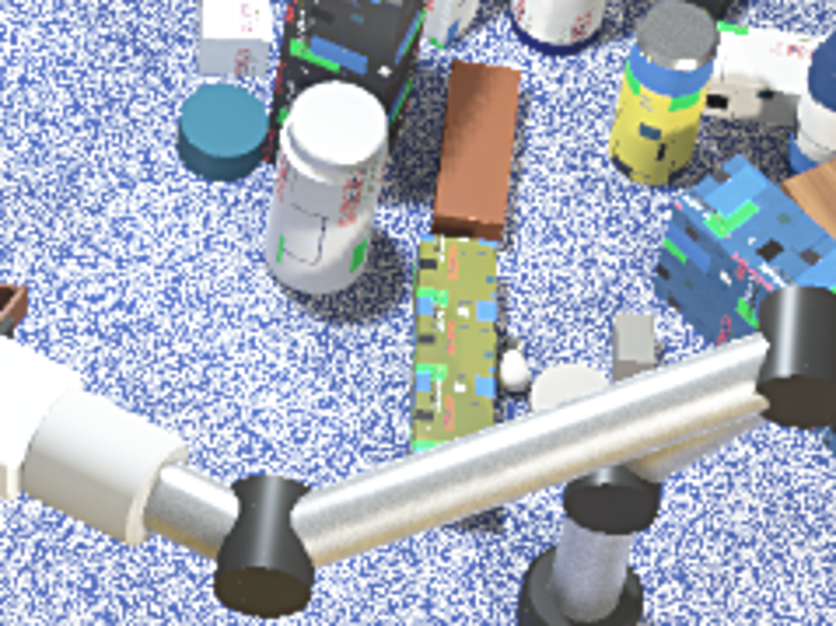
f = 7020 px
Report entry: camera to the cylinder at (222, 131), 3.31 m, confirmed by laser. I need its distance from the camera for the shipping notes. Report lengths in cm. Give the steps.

Distance from the camera ≈ 331.0 cm (your figure)
Answer: 331.0 cm
